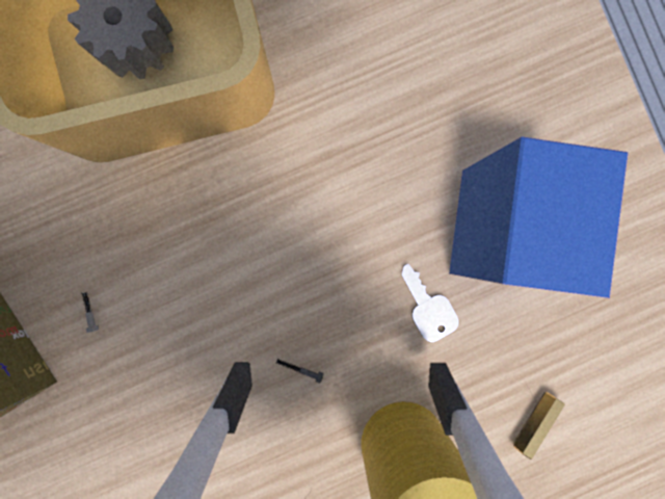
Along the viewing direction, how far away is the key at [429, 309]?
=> 6.5 inches
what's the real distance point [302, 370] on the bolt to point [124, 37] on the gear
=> 6.3 inches
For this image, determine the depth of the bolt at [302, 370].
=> 6.4 inches
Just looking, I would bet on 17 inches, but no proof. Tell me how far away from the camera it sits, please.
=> 6.4 inches
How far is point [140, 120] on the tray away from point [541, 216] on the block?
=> 5.8 inches
